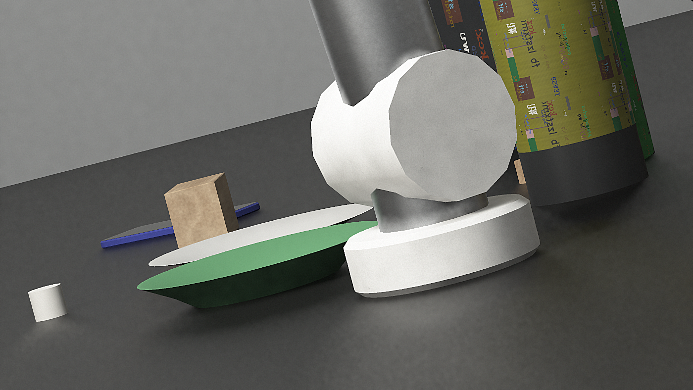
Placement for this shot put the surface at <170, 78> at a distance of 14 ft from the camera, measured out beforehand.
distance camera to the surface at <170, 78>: 14 ft
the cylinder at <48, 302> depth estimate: 5.3 ft
